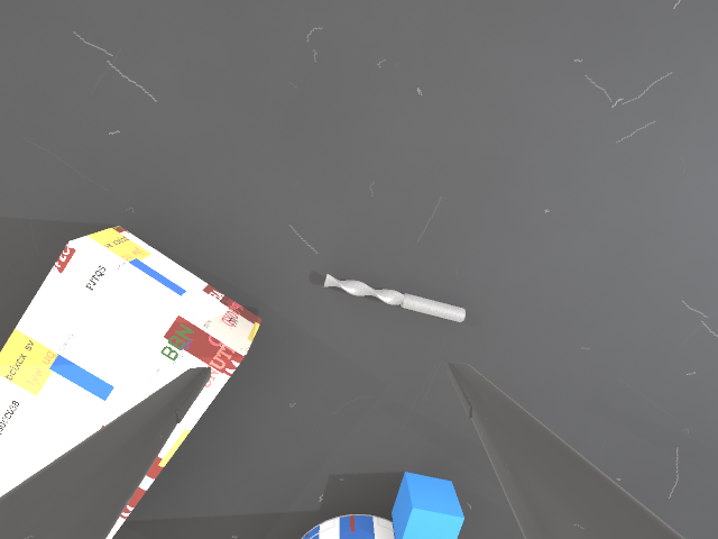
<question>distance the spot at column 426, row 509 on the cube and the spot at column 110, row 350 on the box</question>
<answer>about 15.8 centimeters</answer>
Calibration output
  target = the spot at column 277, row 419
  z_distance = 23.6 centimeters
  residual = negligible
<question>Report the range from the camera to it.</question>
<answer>23.6 centimeters</answer>
